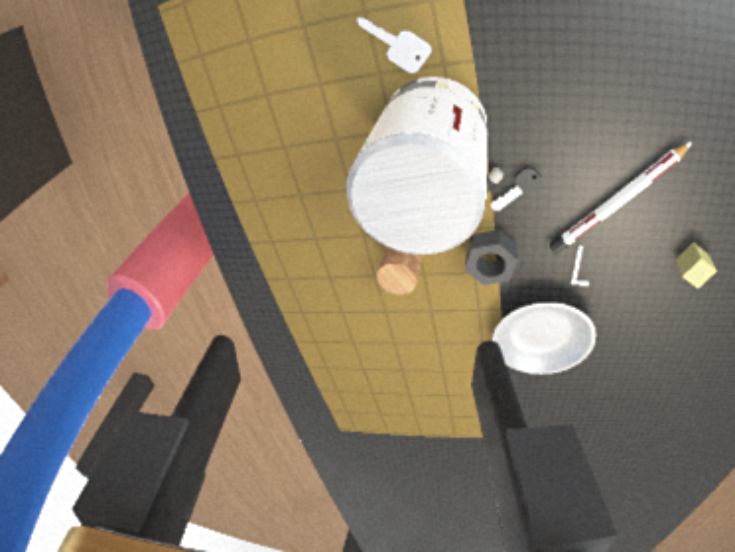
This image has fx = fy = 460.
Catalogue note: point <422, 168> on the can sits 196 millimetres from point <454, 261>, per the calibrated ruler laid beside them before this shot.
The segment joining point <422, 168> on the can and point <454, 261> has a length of 196 millimetres.
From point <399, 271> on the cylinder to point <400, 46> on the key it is 184 millimetres.
